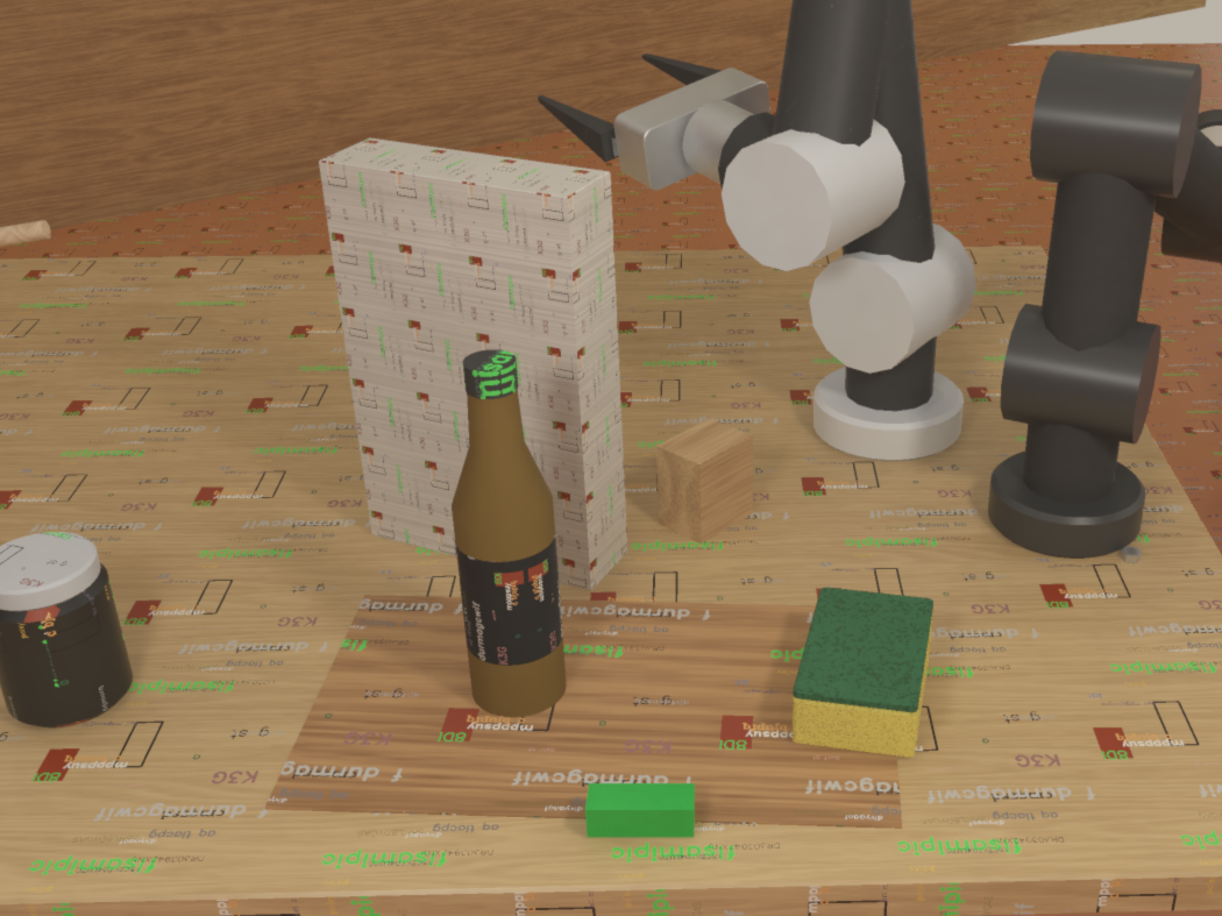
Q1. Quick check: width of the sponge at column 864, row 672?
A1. Approximately 7.5 cm

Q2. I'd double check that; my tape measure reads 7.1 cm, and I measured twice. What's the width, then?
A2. 7.1 cm

